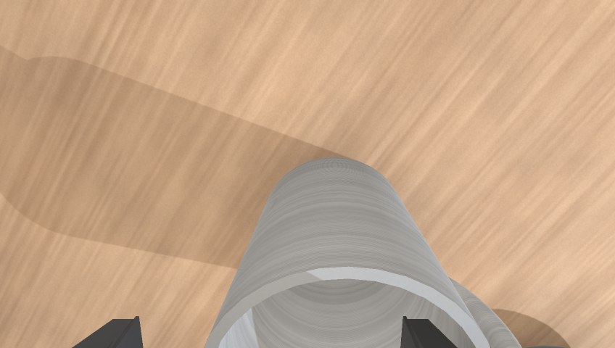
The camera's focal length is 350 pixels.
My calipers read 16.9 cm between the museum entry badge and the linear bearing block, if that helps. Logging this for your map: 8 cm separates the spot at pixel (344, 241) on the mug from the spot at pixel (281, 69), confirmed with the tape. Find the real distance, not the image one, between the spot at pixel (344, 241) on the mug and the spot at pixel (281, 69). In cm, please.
8 cm.
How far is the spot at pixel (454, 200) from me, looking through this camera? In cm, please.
13.8 cm.
